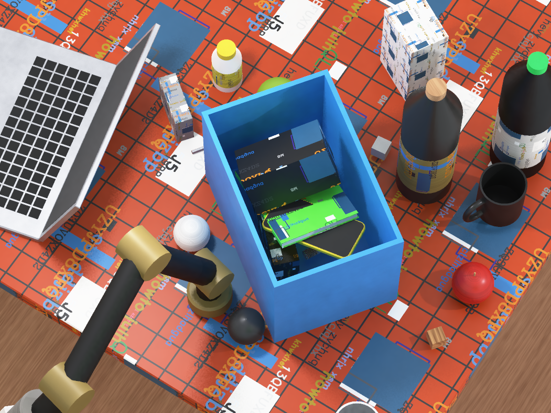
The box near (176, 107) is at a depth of 3.58 meters.
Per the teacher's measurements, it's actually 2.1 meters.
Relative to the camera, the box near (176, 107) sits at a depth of 2.1 meters.
